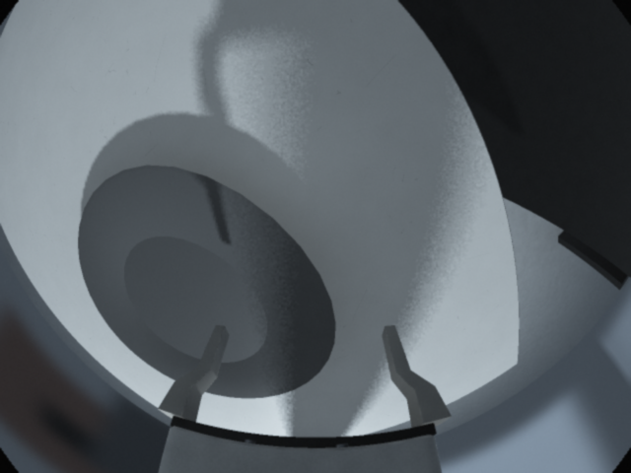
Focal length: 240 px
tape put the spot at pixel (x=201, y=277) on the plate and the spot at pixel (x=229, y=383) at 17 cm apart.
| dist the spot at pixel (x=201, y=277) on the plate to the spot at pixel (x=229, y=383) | 17 cm. |
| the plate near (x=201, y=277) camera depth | 20 cm. |
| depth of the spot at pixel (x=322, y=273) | 20 cm. |
